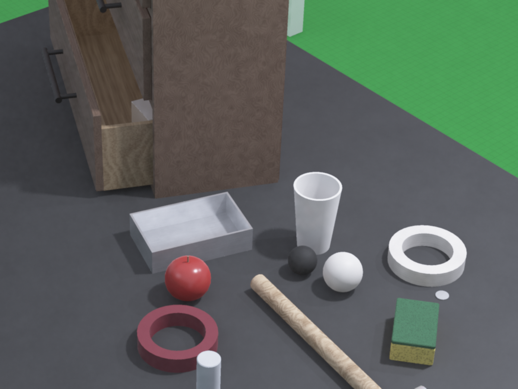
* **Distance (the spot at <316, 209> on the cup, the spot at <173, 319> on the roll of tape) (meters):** 0.3
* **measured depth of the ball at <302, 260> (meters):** 1.9
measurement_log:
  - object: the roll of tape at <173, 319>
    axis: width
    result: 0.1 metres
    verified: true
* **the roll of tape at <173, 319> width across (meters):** 0.1
